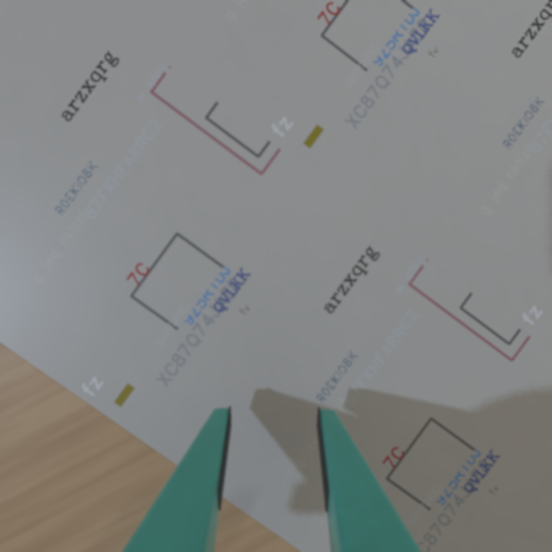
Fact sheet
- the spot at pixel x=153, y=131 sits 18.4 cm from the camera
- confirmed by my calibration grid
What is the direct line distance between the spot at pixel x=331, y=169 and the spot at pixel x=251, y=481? 13.3 cm.
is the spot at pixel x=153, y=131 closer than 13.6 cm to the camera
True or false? False.
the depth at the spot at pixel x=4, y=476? 18.7 cm.
